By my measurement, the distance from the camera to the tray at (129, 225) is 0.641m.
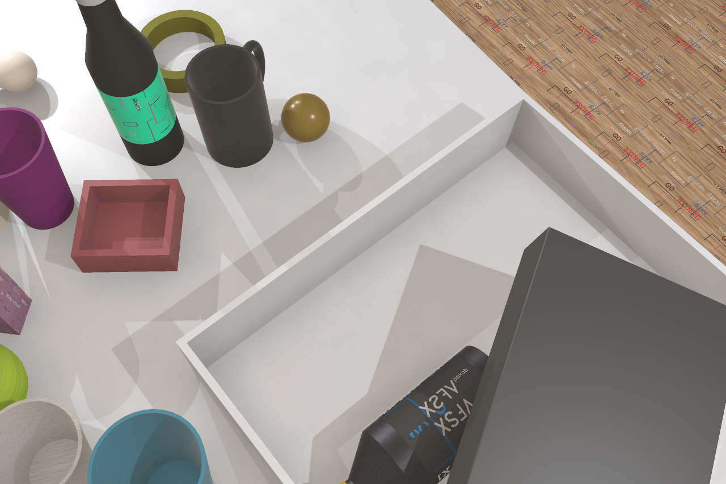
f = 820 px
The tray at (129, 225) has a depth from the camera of 0.641m.
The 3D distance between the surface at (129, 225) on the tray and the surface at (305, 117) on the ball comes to 0.163m.
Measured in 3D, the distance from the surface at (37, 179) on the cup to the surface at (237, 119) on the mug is 0.149m.
